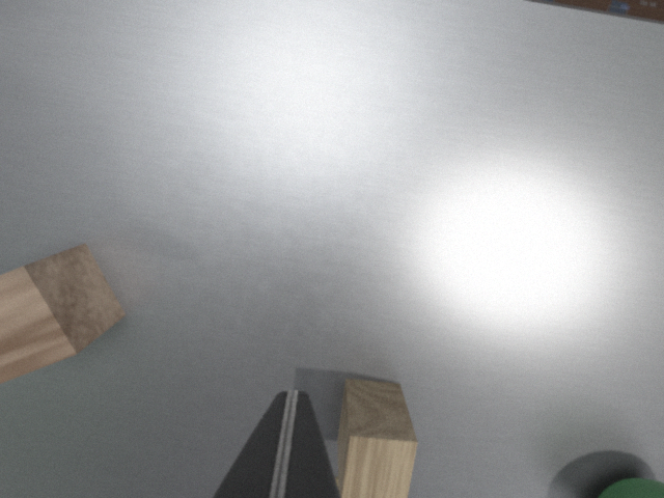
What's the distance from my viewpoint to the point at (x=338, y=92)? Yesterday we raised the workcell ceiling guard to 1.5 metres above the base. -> 0.177 metres.
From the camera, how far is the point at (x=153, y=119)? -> 0.179 metres.
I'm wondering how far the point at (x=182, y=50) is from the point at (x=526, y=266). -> 0.187 metres.
